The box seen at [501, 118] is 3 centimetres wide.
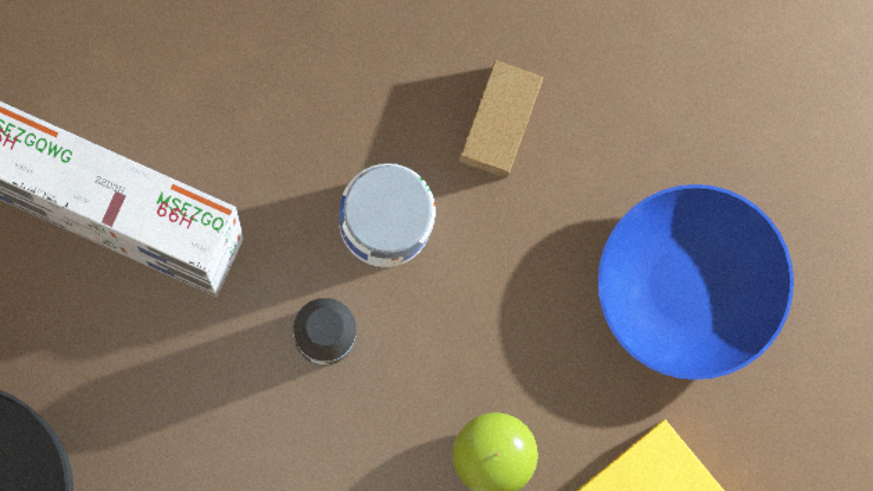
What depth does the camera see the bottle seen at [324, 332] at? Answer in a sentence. The bottle seen at [324, 332] has a depth from the camera of 207 centimetres.
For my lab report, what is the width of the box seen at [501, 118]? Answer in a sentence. In reality, the box seen at [501, 118] is 3 centimetres wide.
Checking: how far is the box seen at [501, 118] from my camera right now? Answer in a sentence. Relative to the camera, the box seen at [501, 118] sits at a depth of 213 centimetres.
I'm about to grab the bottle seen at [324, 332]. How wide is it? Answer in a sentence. For the bottle seen at [324, 332], the width is 4 centimetres.
